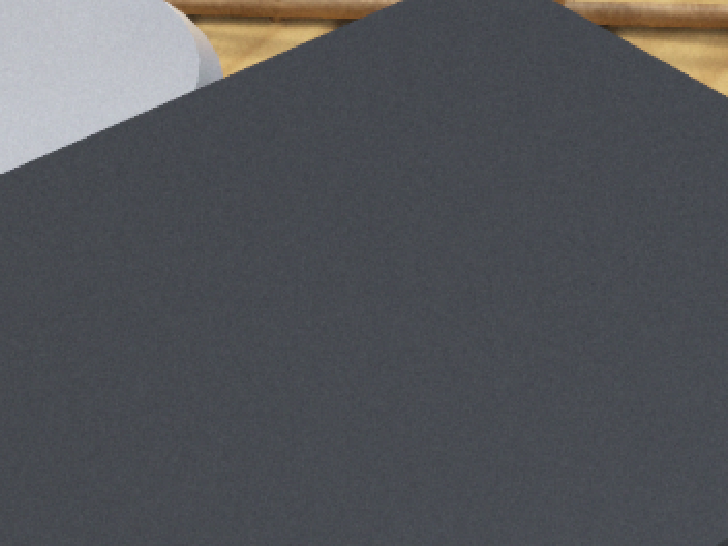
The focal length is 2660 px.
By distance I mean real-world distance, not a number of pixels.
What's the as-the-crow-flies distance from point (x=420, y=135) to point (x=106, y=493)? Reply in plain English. About 90 mm.
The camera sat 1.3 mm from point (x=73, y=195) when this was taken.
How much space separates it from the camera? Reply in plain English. Roughly 375 mm. The 1.3 mm figure must have the wrong number or unit.
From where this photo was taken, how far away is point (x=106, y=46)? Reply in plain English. Around 433 mm.
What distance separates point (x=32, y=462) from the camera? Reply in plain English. Somewhere near 328 mm.
